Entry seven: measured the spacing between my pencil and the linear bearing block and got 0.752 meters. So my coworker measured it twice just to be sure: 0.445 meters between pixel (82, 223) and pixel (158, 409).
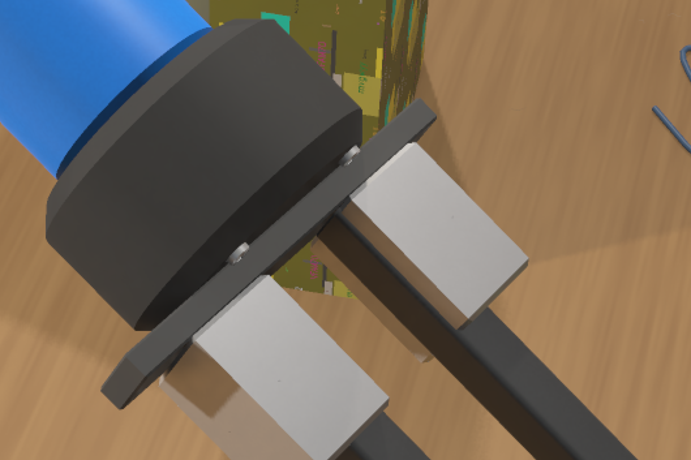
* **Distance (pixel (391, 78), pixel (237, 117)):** 0.441 meters
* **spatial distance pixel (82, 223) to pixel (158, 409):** 0.445 meters
